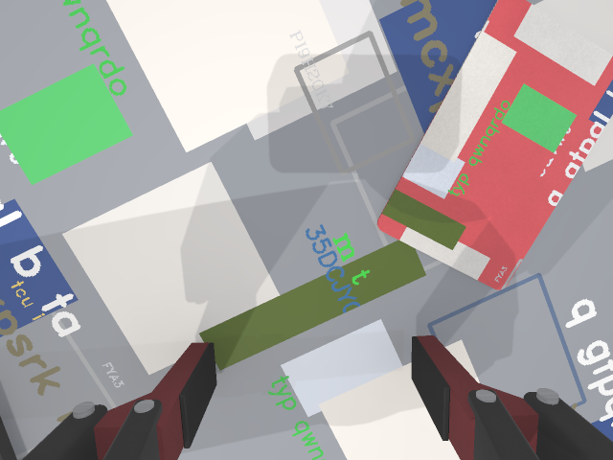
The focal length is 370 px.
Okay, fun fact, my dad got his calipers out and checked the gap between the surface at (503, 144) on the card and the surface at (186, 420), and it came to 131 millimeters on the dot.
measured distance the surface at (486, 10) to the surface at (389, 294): 99 millimeters
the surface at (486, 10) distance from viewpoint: 117 millimeters
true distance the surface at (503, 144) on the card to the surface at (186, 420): 131 millimeters
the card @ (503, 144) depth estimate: 124 millimeters
